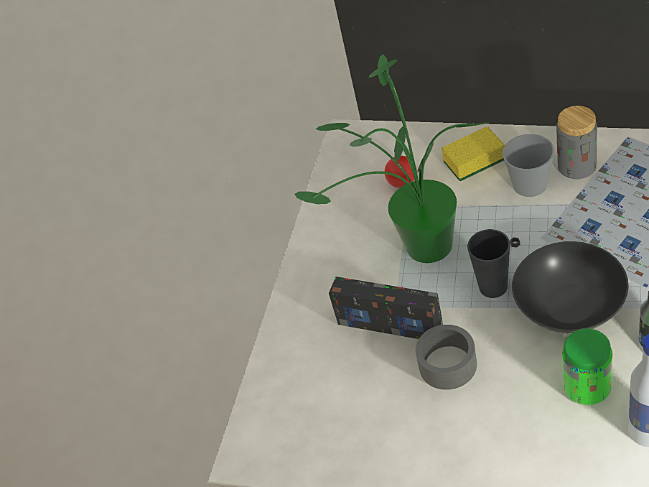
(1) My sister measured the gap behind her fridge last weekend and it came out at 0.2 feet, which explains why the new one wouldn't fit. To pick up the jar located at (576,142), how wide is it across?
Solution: about 0.2 feet
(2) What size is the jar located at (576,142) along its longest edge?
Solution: about 0.4 feet
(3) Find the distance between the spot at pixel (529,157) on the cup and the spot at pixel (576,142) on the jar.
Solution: about 0.4 feet
